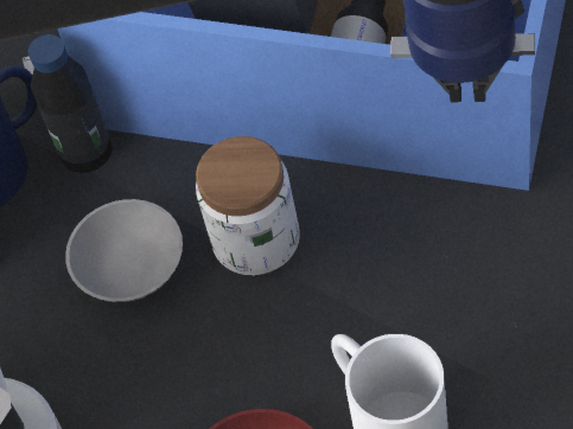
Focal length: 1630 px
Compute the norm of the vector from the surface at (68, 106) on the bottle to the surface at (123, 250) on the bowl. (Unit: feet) Approximately 0.4 ft.
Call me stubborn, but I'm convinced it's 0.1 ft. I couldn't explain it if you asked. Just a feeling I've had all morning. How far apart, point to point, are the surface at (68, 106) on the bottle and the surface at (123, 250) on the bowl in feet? Approximately 0.4 ft.
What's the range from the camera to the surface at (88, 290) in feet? Approximately 4.5 ft.
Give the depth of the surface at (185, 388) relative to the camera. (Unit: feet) Approximately 4.4 ft.
